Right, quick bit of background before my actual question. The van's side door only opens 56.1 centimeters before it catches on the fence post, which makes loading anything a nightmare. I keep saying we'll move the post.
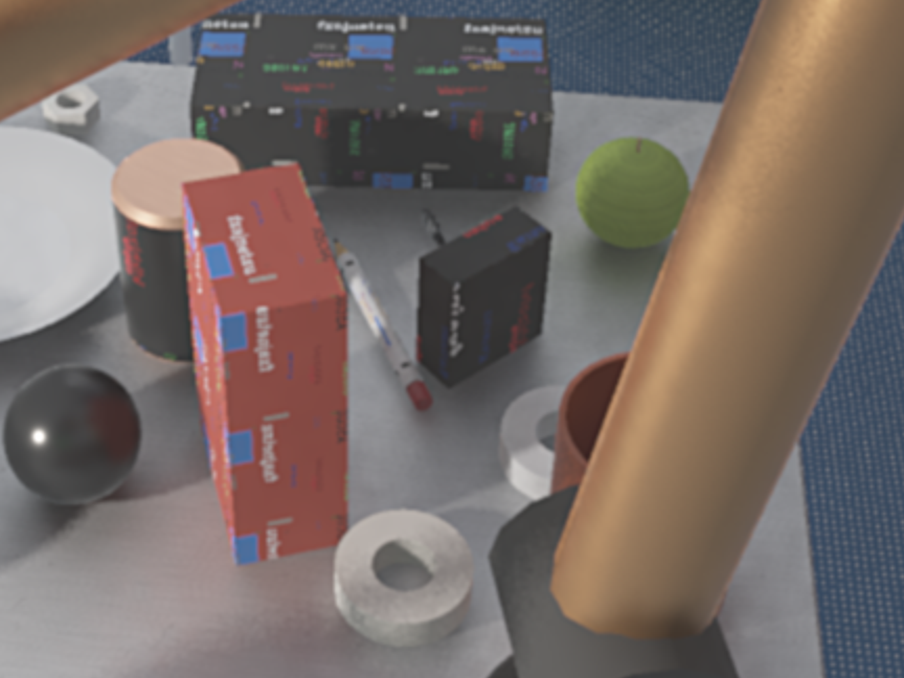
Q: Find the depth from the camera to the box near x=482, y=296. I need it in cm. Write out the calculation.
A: True size ≈ 8.4 cm
Edges: (417, 333), (549, 255)
Apparent size = √((549 − 417)² + (333 − 255)²) = 153 px
Focal length ≈ 1740 px
Depth = focal length × true size ÷ apparent size = 1740 × 8.4 ÷ 153 = 95.5 cm
